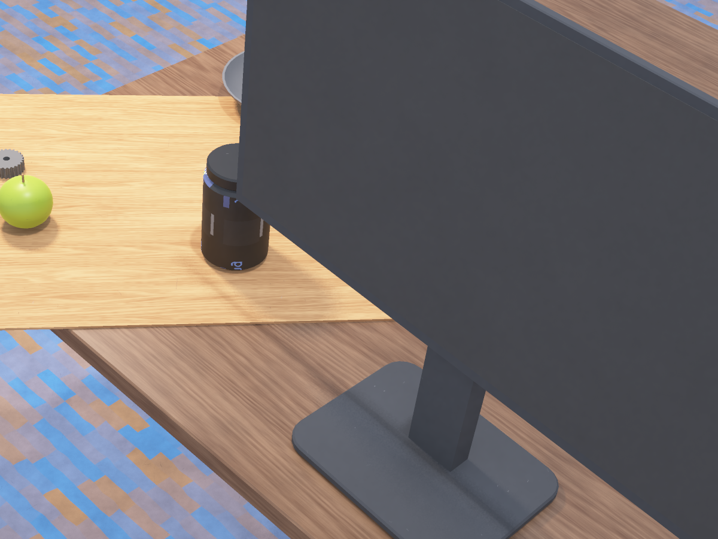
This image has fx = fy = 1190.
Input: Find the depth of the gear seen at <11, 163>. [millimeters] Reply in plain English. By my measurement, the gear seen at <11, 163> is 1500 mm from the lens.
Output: 1500 mm from the camera.
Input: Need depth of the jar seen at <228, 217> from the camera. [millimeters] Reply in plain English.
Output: The depth is 1360 mm.
